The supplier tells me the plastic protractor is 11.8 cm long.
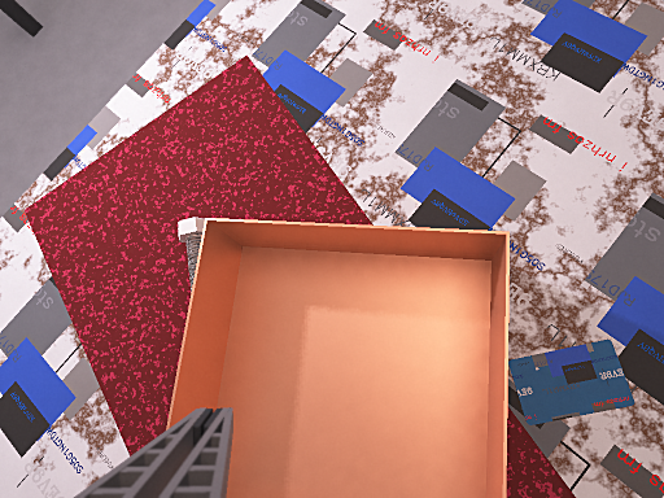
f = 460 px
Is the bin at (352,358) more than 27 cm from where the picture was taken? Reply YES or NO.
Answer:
YES
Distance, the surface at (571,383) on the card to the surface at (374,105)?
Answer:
32.3 cm
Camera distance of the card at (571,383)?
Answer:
38.8 cm
